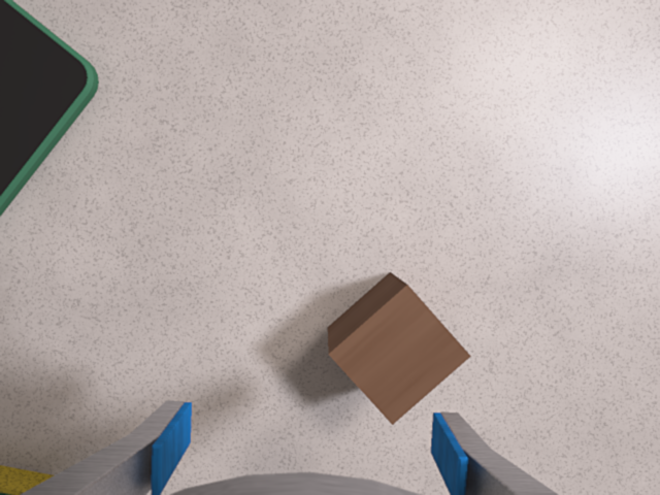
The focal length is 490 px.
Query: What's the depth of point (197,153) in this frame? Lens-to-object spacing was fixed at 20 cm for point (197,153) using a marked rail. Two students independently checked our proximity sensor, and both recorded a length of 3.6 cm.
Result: 20 cm
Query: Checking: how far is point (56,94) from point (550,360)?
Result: Approx. 22.7 cm
